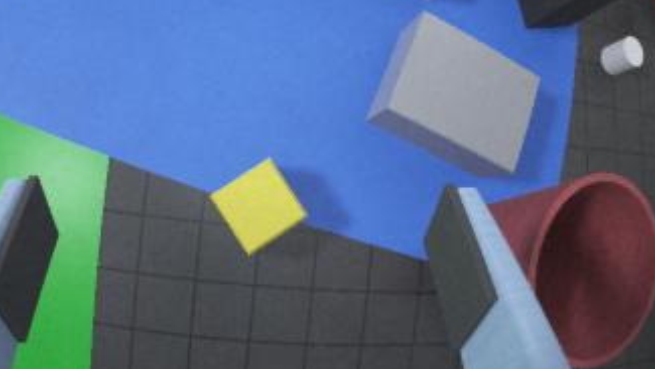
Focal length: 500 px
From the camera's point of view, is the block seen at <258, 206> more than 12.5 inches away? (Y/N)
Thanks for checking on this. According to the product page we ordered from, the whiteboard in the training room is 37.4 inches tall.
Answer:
N
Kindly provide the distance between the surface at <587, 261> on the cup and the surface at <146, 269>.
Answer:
The vector from the surface at <587, 261> on the cup to the surface at <146, 269> has a length of 8.1 inches.
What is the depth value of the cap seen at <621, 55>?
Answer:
Measured from the camera, the cap seen at <621, 55> is 10.9 inches away.
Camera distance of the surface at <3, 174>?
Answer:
The scene depth at the surface at <3, 174> is 29.4 inches.
